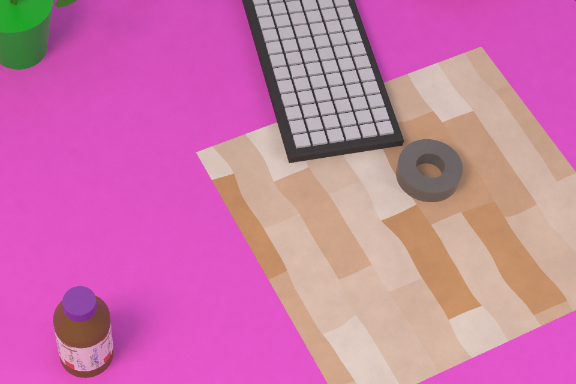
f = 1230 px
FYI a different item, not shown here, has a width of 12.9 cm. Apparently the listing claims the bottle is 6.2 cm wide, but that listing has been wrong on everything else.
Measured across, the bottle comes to 5.1 cm.
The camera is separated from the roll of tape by 131.8 cm.
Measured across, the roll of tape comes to 7 cm.
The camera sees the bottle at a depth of 112 cm.
